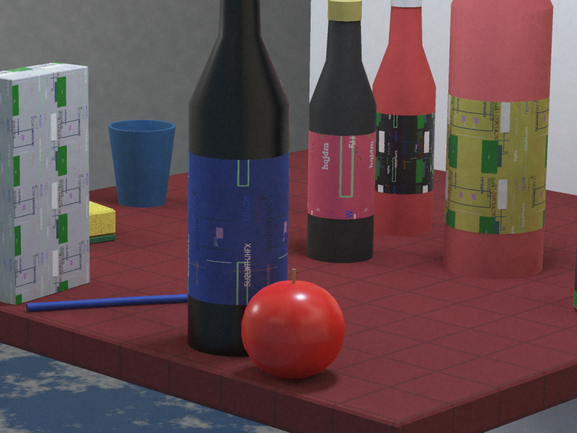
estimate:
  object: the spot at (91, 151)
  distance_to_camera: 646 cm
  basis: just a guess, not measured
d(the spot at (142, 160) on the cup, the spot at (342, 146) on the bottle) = 29 cm.
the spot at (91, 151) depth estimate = 522 cm.
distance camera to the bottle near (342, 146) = 179 cm.
